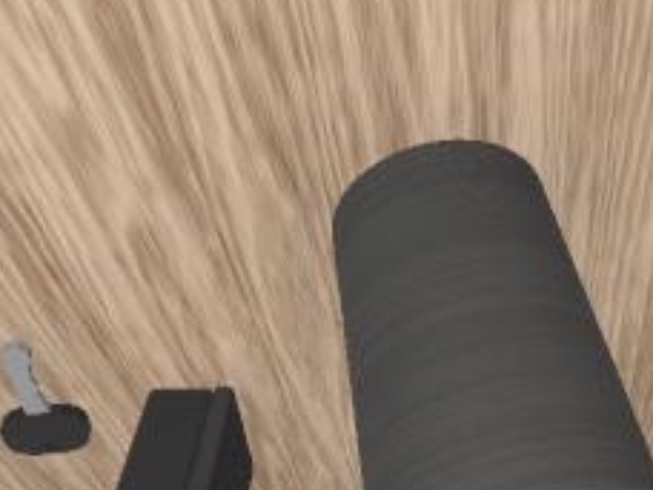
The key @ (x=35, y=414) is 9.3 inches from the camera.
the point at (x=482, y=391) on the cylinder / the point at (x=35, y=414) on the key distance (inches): 5.9
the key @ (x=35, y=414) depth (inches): 9.3
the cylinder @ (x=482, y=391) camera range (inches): 5.2
